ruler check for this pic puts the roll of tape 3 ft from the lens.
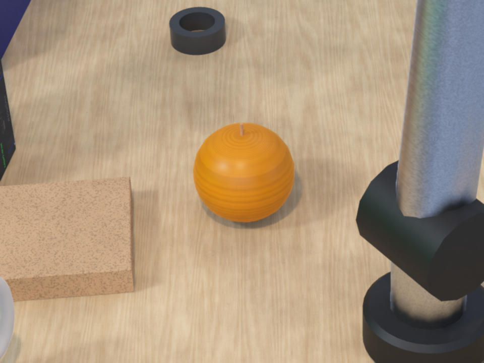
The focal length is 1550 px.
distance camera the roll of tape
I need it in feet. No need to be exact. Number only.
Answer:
3
